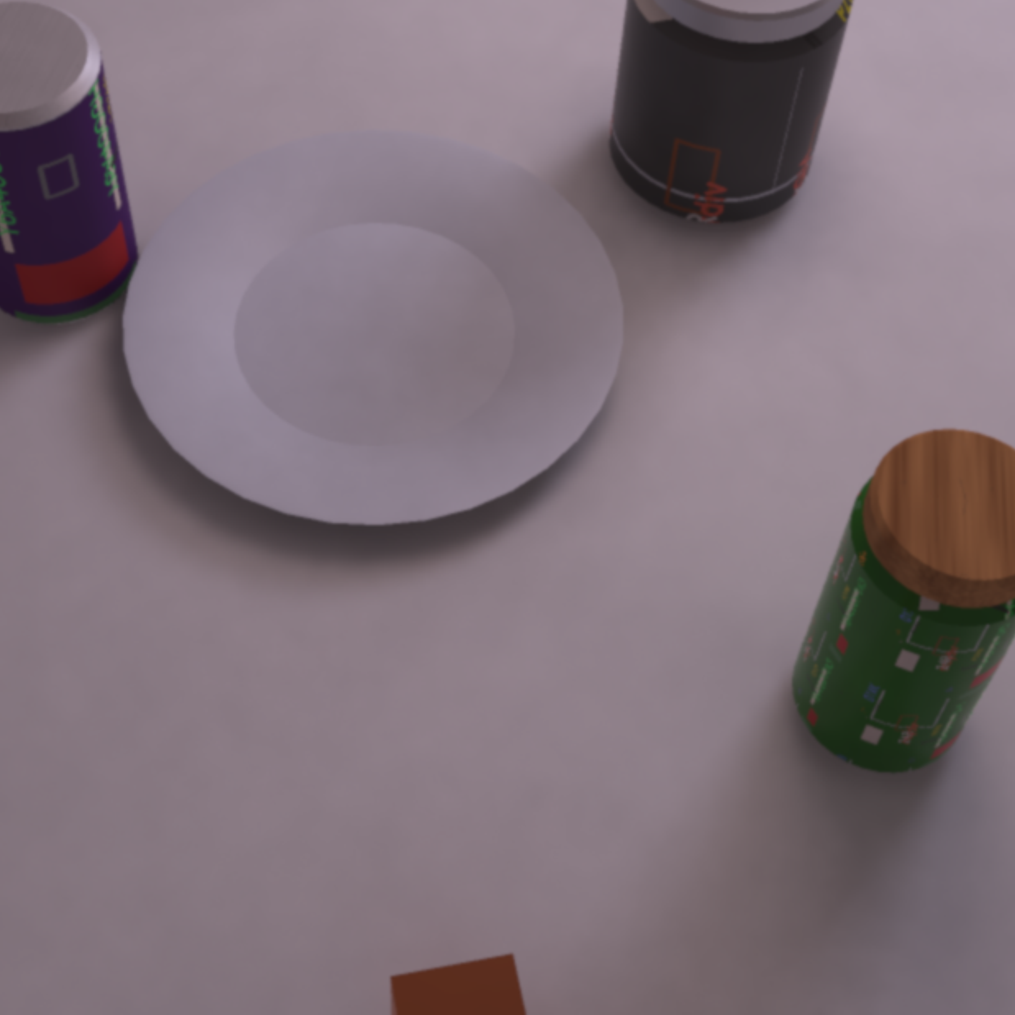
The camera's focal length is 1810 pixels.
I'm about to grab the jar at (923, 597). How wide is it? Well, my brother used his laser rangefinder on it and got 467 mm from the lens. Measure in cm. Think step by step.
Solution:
Distance from the camera = 46.7 cm (as stated)
Edge pixels: (837, 551), (1007, 649)
Apparent size = √((1007 − 837)² + (649 − 551)²) = 196 px
True size = distance from the camera × apparent size / focal length = 46.7 × 196 / 1810 = 5.1 cm
